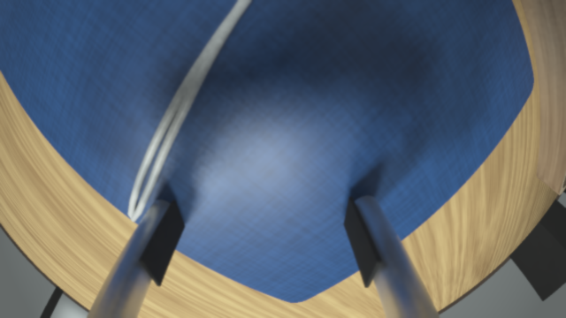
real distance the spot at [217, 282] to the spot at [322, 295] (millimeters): 64
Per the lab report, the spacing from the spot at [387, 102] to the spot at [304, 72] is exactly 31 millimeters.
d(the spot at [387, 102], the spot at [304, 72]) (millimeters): 31
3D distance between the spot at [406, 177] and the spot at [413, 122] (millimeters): 25
